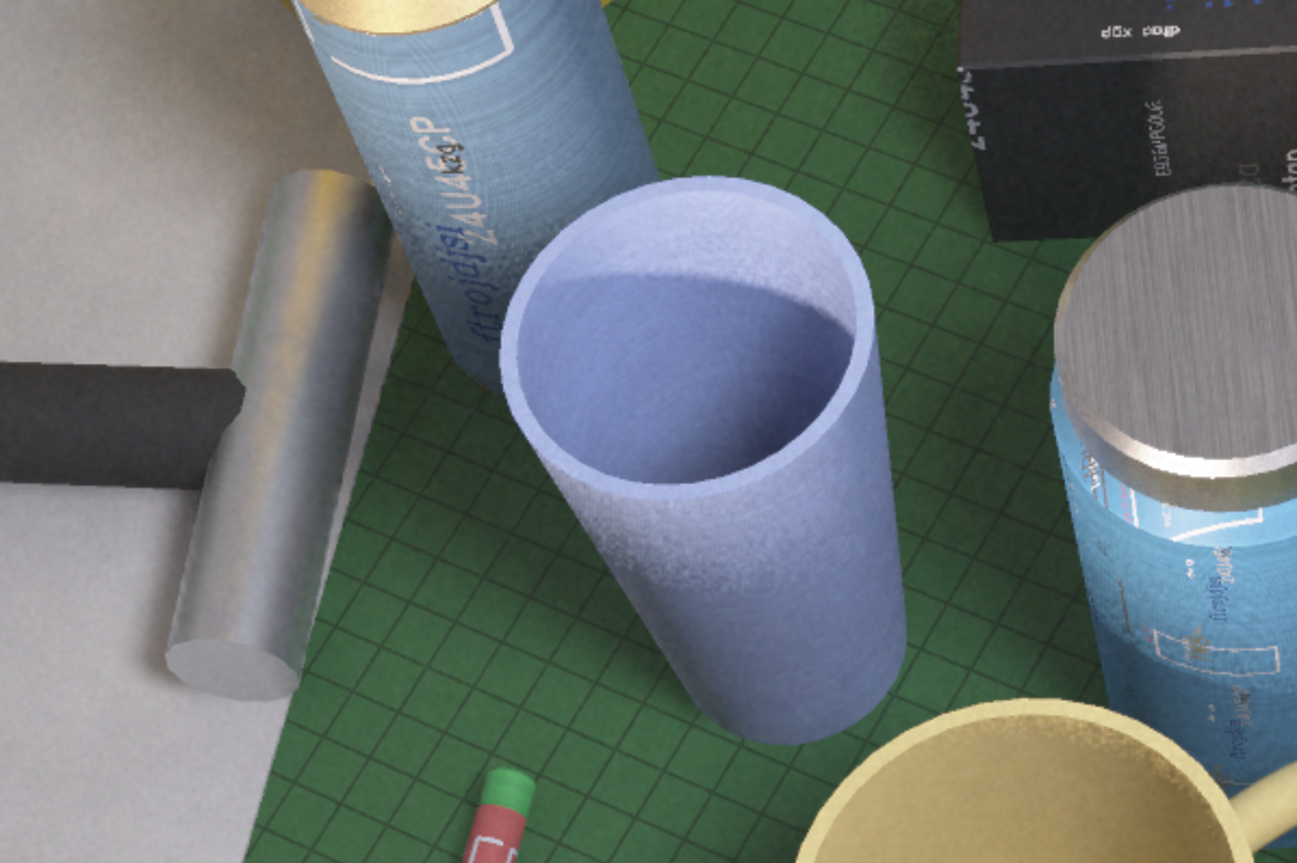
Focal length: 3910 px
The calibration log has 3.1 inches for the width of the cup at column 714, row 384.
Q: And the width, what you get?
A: Based on your figure, 3.1 inches.
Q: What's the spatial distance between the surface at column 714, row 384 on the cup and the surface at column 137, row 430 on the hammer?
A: Straight line: 6.8 inches.
